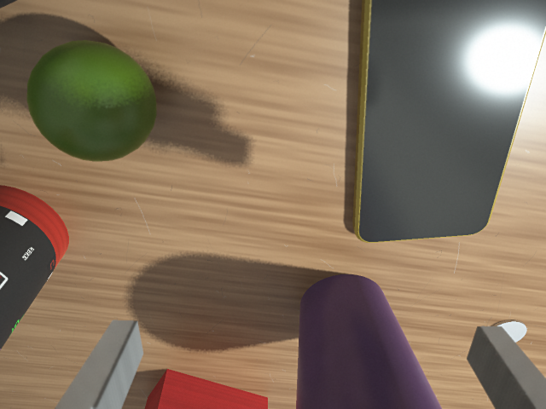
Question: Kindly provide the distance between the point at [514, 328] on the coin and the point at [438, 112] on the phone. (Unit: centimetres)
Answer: approx. 17.5 centimetres

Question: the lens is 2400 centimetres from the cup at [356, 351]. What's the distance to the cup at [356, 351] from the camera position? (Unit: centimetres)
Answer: It looks closer to 17 centimetres, so I'd double-check that 2400 centimetres.

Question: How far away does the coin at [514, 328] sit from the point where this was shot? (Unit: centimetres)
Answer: approx. 24.5 centimetres

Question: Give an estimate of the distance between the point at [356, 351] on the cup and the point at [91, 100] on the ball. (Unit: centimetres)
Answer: approx. 14.8 centimetres

